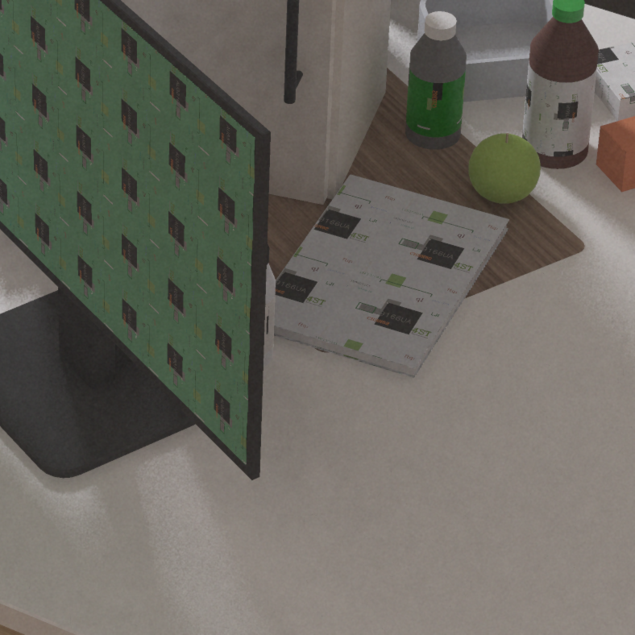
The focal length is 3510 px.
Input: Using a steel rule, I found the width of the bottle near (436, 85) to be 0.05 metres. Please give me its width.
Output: 0.05 metres
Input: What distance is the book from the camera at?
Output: About 3.05 metres
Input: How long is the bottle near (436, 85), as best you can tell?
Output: About 0.13 metres
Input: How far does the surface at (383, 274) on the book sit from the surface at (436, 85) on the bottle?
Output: About 0.21 metres
